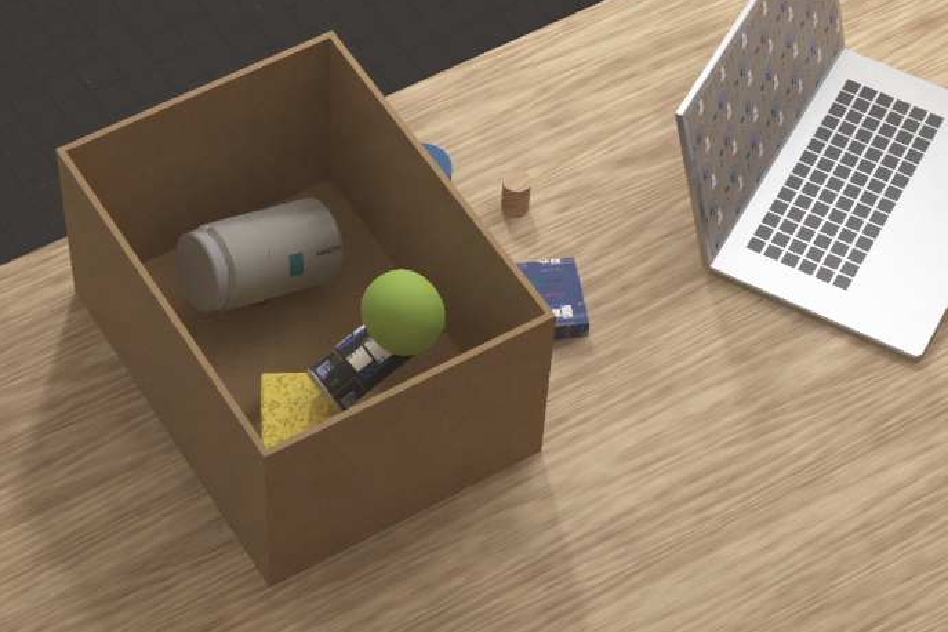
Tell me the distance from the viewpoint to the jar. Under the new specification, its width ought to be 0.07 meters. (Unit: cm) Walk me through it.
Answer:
True span: about 8.6 cm
Edge pixels: (247, 212), (271, 297)
Apparent span = sqrt((271 - 247)^2 + (297 - 212)^2) = 88 px
Focal length: about 2630 px
Distance = focal length * true span / apparent span = 2630 * 8.6 / 88 = 257.0 cm
